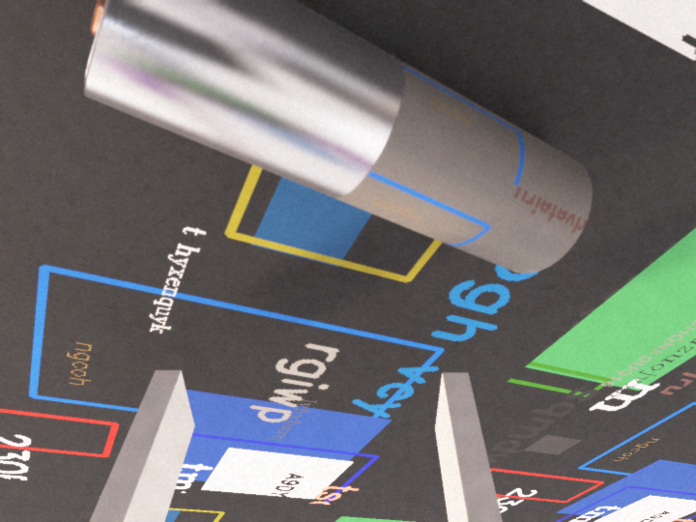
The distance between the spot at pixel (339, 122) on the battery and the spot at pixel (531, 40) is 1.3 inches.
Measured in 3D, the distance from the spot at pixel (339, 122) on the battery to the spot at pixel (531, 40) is 1.3 inches.
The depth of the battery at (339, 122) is 2.4 inches.
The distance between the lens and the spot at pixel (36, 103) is 3 inches.
